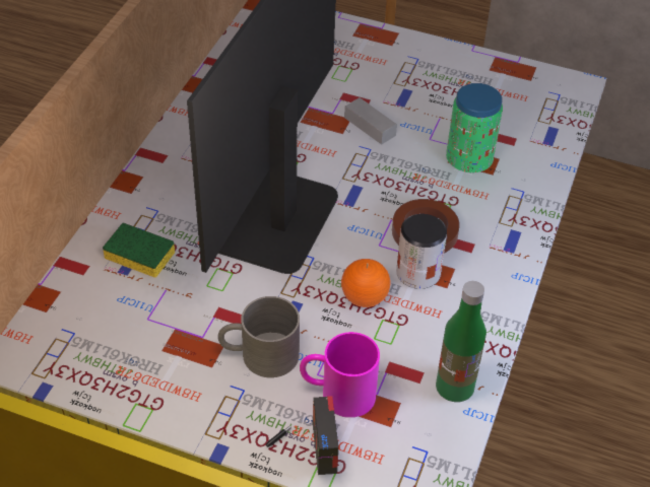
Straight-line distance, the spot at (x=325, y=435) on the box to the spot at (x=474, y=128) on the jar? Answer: about 2.2 feet
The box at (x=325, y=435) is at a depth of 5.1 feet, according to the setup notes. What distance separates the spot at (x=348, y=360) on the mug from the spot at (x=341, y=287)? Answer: about 0.5 feet
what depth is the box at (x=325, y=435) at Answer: 5.1 feet
